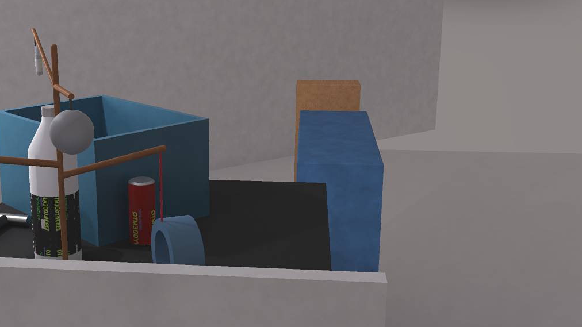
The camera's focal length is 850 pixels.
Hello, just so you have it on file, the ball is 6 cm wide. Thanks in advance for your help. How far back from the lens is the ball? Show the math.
True size: about 6.0 cm (from the question)
Edges: (49, 132), (94, 132)
Size in pixels = 94 - 49 = 45 px
Distance = focal length * true size / size in pixels = 850 * 6.0 / 45 = 113.3 cm
